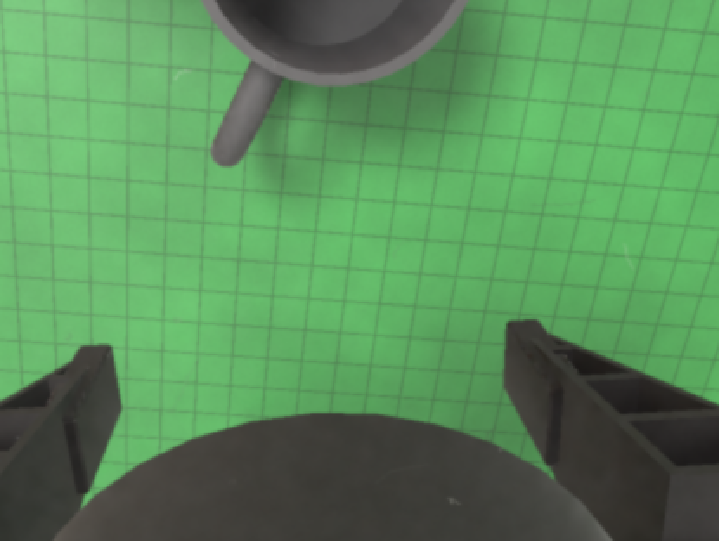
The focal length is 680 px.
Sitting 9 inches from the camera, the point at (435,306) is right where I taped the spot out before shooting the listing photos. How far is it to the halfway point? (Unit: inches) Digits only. 4.5
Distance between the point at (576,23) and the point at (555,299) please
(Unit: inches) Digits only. 3.4
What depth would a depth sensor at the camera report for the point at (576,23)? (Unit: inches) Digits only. 7.7
